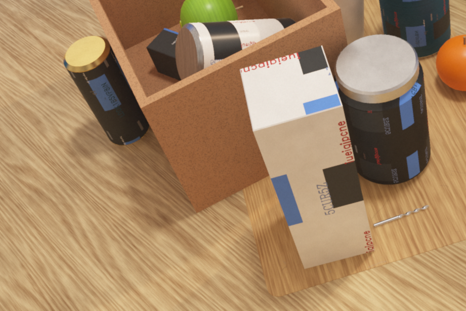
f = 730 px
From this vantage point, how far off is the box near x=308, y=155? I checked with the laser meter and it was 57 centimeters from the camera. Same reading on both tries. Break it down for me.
Distance ≈ 57.0 cm (from the question)
So the depth is 57.0 cm.
